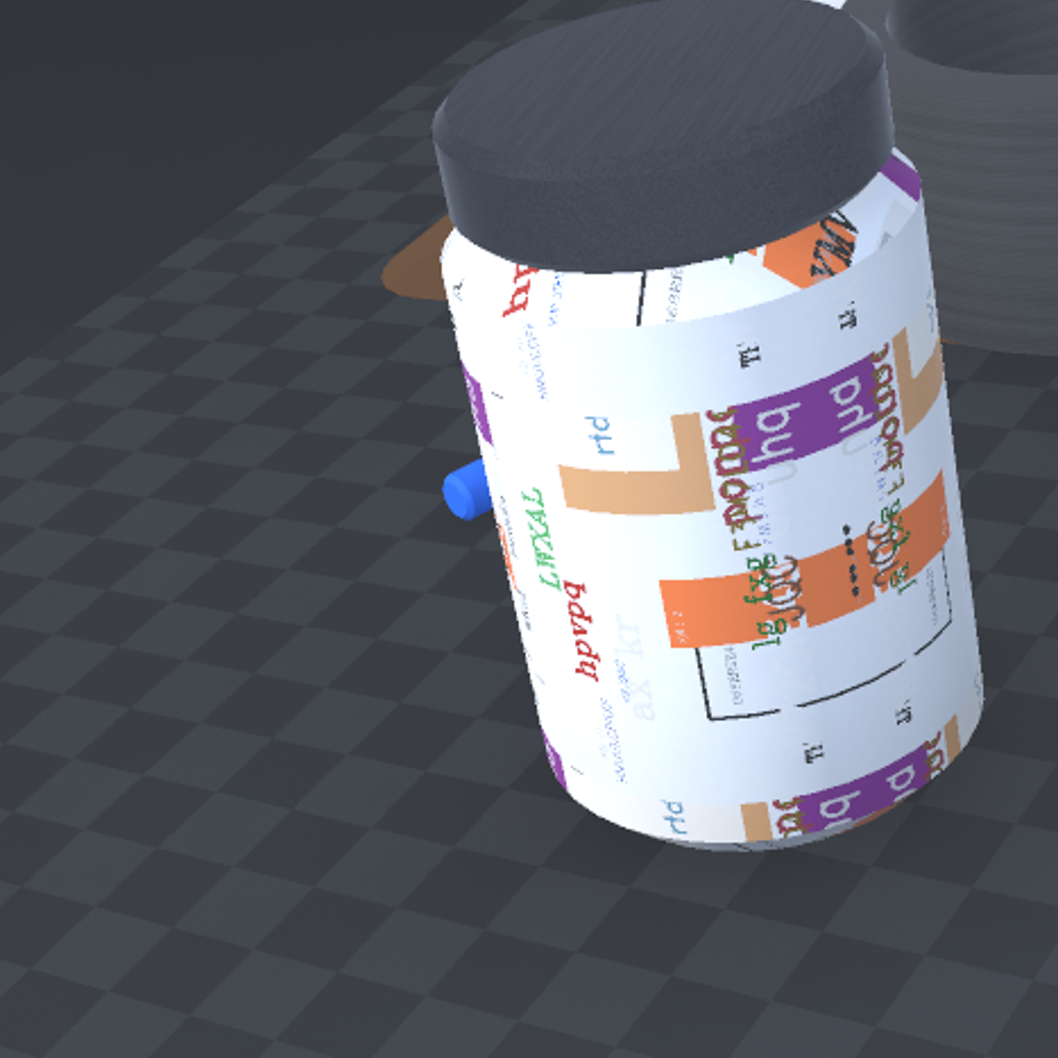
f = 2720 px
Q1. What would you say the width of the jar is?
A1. Around 60 mm.

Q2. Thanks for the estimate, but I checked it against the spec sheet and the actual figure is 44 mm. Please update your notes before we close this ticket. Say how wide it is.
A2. 44 mm.

